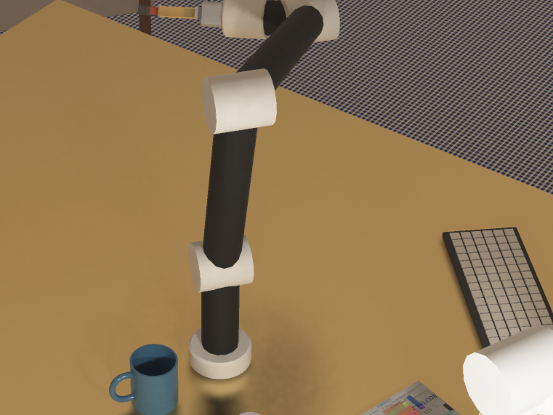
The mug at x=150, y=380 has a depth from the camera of 2.3 metres.
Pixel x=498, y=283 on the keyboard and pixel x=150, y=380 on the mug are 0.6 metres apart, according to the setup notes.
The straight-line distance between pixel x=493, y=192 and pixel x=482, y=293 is 0.3 metres.
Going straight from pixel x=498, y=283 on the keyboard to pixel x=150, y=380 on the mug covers 0.6 metres.
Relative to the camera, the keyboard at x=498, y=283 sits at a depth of 2.4 metres.
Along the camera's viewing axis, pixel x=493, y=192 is 2.6 metres out.
